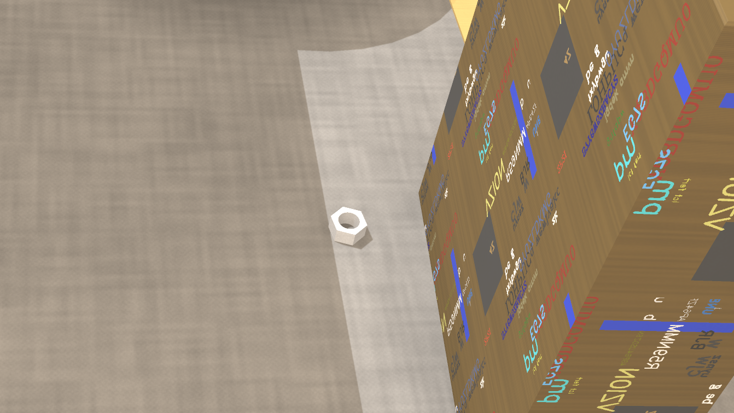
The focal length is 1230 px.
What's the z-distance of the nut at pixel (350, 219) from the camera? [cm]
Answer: 49 centimetres
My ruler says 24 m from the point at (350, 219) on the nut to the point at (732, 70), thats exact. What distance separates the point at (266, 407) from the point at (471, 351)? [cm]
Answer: 7.4 centimetres
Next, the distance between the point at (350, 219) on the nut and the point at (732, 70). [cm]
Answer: 24 m can't be right. It looks like about 24.3 centimetres.
